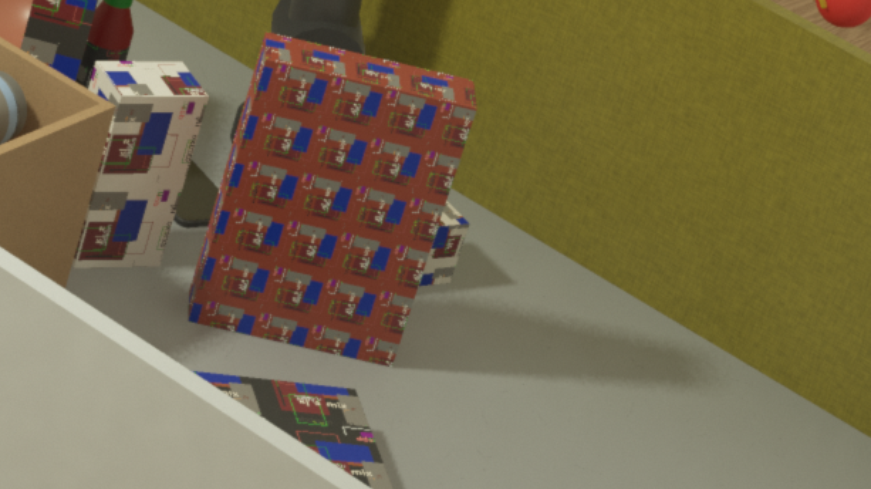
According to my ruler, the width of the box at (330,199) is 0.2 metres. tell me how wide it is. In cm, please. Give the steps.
True span ≈ 20.0 cm, as given
So the width is 20.0 cm.
